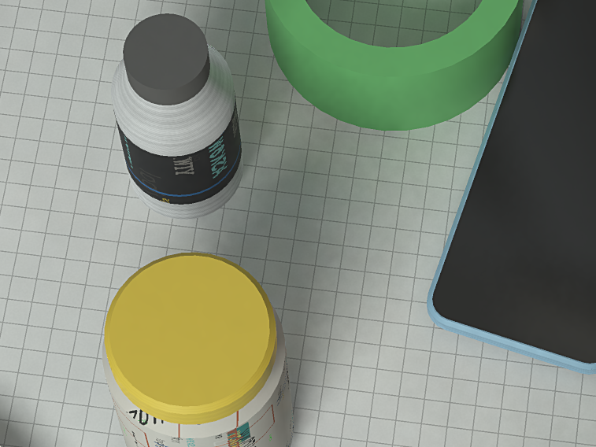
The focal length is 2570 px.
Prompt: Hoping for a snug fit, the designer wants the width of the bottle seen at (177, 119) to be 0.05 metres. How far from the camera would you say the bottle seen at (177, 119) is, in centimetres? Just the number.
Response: 91.3

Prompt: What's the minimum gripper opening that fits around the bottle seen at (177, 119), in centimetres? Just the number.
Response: 4.3

